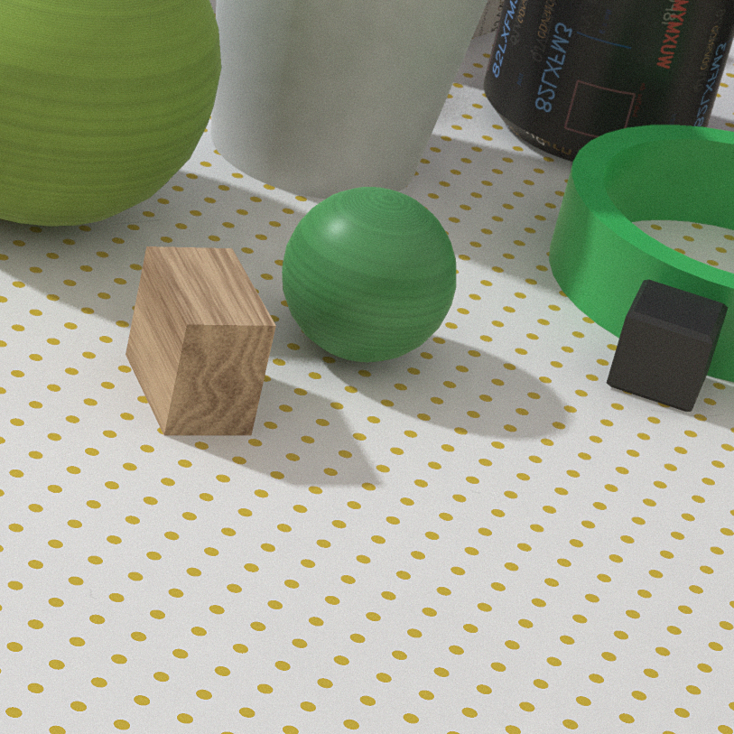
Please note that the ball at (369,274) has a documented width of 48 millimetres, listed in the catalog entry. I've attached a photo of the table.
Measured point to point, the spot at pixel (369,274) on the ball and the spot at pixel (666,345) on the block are 93 millimetres apart.
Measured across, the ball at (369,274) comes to 48 millimetres.
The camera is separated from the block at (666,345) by 805 millimetres.
